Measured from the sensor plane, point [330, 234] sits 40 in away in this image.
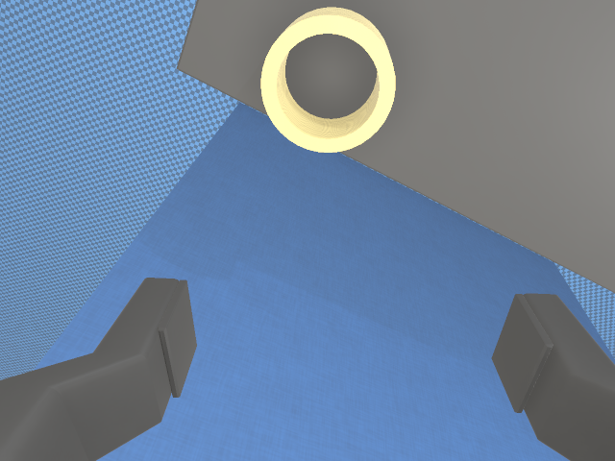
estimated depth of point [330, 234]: 40 in
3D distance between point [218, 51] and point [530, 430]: 33.9 in
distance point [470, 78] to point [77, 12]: 50.9 in
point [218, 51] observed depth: 17.2 in
